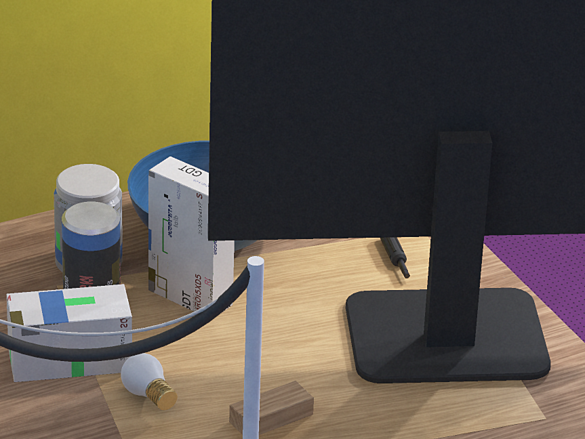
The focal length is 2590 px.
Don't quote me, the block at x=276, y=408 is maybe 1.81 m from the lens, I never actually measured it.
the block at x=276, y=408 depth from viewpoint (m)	2.79
